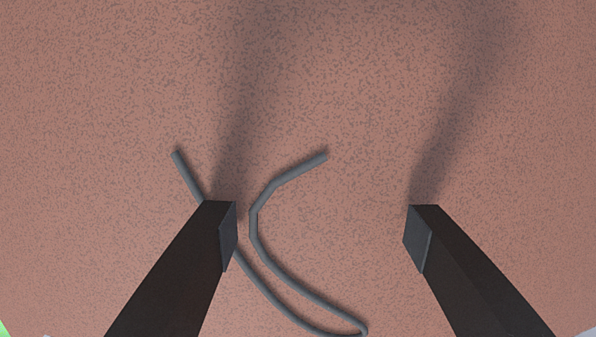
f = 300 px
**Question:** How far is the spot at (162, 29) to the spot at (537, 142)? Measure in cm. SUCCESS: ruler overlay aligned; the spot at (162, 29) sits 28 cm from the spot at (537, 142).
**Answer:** 28 cm, going by the figure you gave.

